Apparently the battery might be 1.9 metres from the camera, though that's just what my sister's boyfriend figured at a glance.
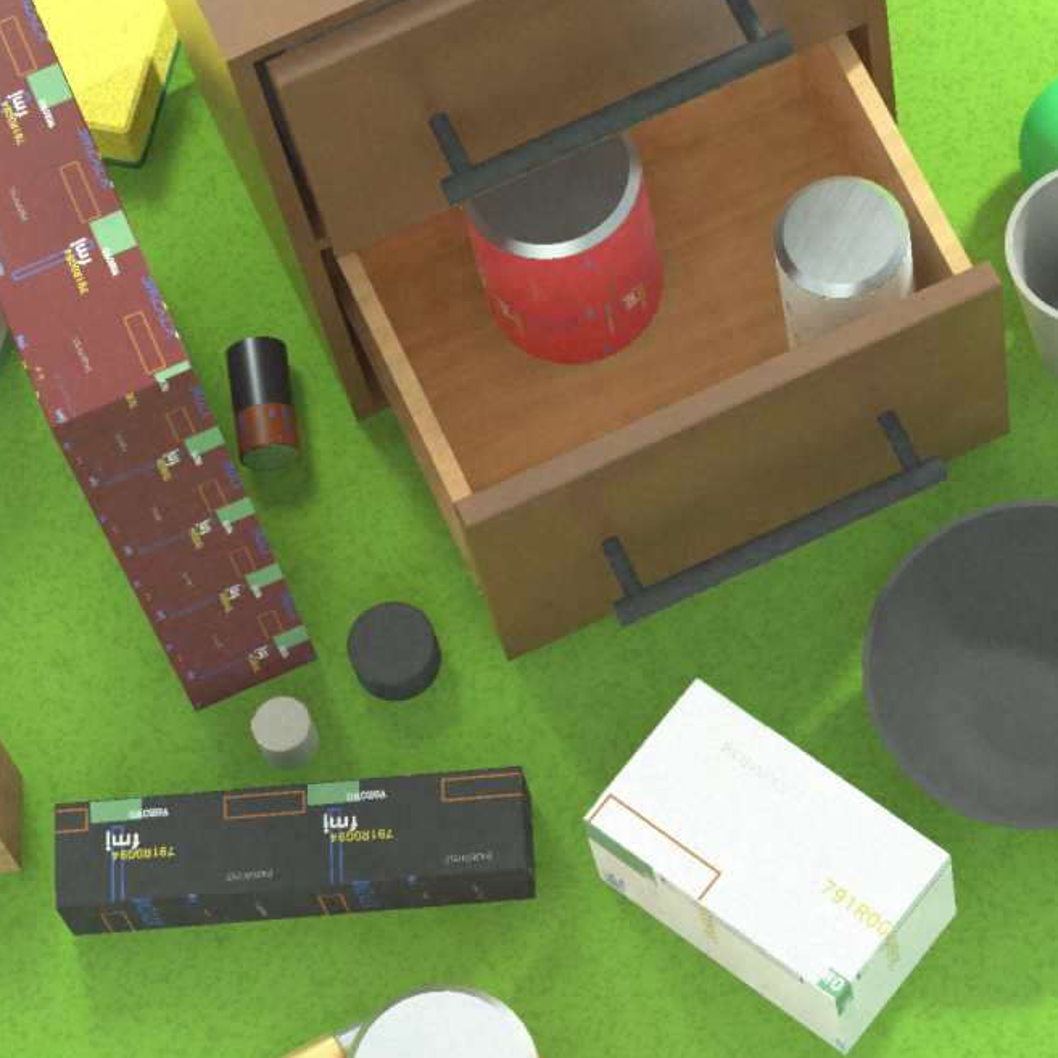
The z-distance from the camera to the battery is 1.98 metres.
